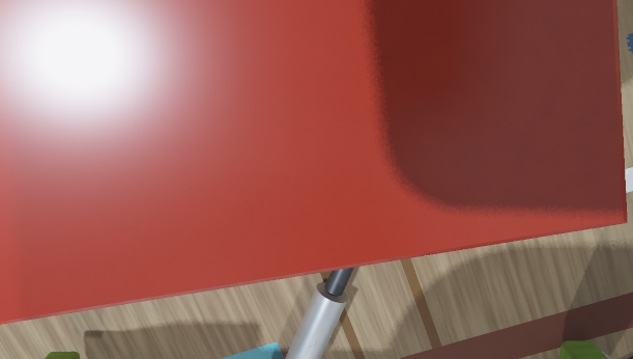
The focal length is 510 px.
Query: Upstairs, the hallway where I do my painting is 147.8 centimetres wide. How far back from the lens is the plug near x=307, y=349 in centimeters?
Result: 10.6 centimetres
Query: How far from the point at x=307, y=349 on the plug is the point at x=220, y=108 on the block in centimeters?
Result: 8.4 centimetres
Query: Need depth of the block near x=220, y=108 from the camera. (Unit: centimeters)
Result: 3.3 centimetres
